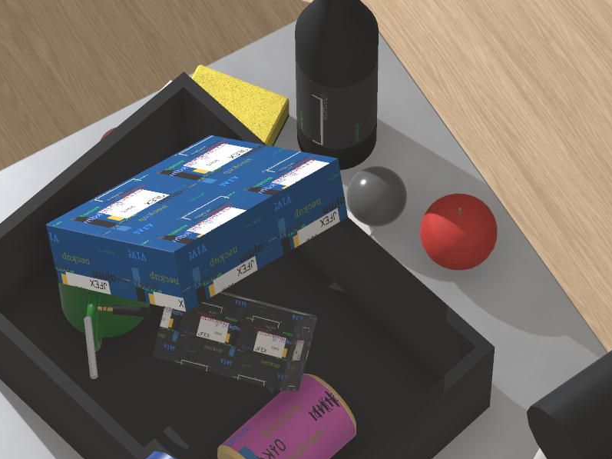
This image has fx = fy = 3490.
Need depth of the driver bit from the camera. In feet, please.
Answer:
The camera is 10.2 feet from the driver bit.
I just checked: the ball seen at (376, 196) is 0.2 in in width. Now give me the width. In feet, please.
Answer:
It looks closer to 0.2 feet, so I'd double-check that 0.2 in.
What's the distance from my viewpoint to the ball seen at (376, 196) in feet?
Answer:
The ball seen at (376, 196) sits about 10.6 feet away.
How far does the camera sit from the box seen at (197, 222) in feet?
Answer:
About 9.9 feet from the camera.
